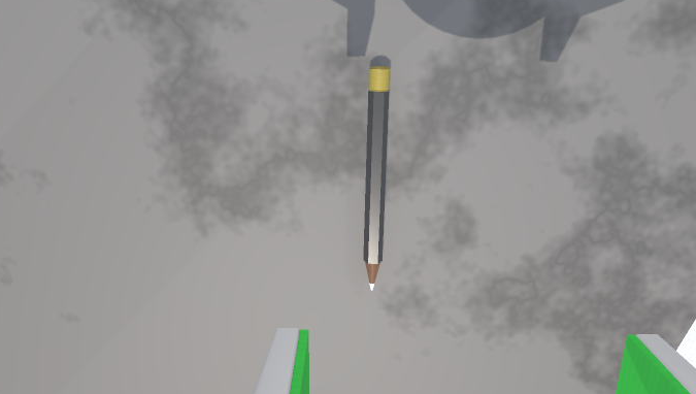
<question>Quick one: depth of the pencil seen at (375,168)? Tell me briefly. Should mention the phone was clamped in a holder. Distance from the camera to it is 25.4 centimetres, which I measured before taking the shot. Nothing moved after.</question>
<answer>Depth: 25.4 centimetres.</answer>
